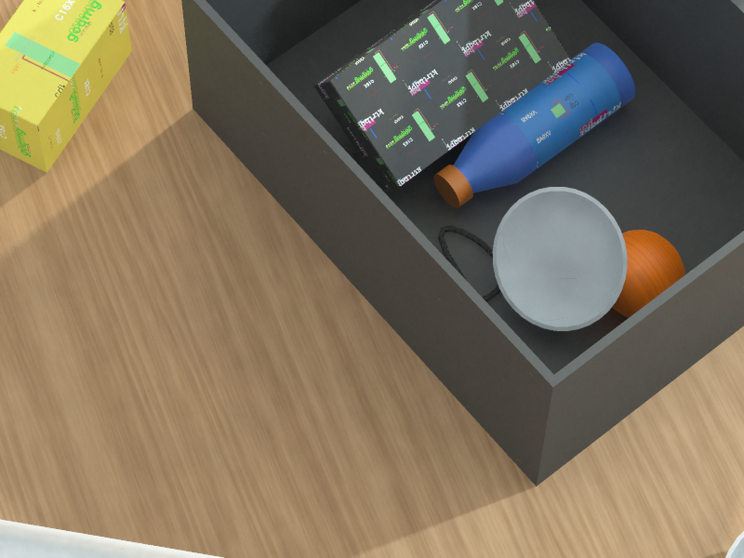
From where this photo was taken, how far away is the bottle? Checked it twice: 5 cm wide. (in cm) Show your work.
Real size = 5.0 cm (from the question)
Endpoints: (513, 103), (552, 157)
Apparent size = √((552 − 513)² + (157 − 103)²) = 67 px
Focal length ≈ 2610 px
Distance = focal length × real size ÷ apparent size = 2610 × 5.0 ÷ 67 = 194.8 cm
